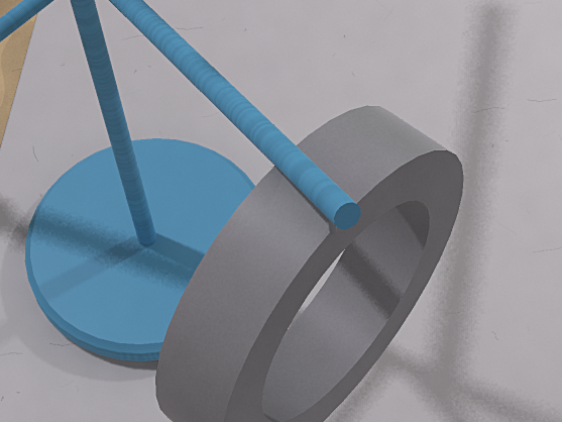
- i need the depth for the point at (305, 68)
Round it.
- approximately 77 cm
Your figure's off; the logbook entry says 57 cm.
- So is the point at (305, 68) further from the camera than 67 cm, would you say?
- nope
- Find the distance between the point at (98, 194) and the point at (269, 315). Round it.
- approximately 25 cm
